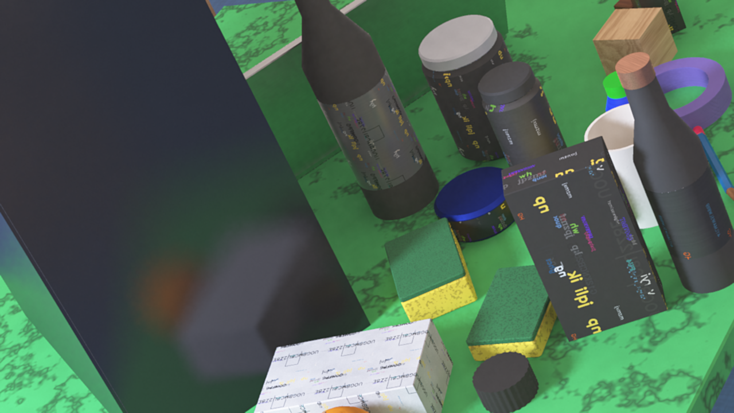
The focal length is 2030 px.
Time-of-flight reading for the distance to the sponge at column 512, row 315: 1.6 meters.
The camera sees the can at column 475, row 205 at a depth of 1.7 meters.
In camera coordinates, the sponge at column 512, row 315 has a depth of 1.6 meters.
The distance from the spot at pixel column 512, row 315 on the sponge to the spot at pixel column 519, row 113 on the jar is 0.2 meters.
